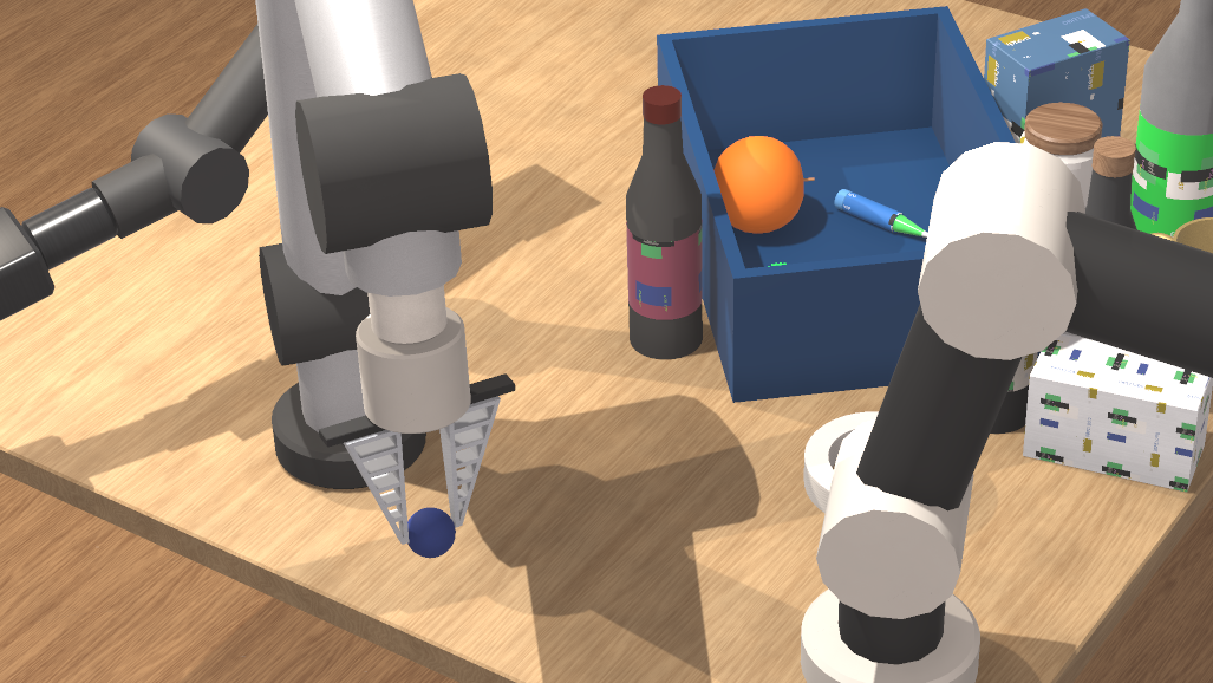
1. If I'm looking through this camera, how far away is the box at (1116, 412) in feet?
Roughly 6.5 feet.
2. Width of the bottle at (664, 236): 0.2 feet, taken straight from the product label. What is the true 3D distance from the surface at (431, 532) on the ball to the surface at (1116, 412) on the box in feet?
Roughly 2 feet.
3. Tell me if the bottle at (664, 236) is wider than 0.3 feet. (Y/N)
N.
